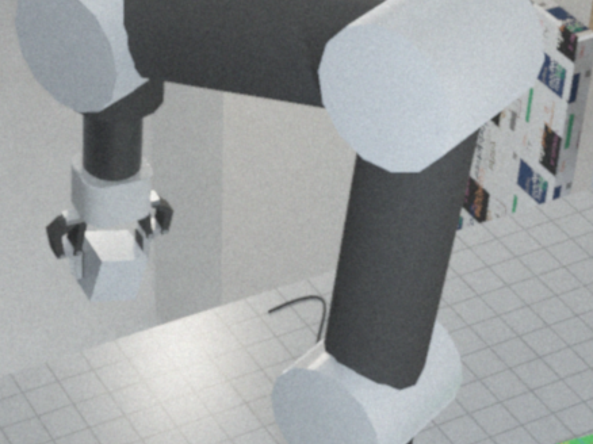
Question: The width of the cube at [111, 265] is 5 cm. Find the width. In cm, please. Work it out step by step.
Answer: Real size = 5.0 cm (your figure)
No estimate is needed, so the answer is 5.0 cm.
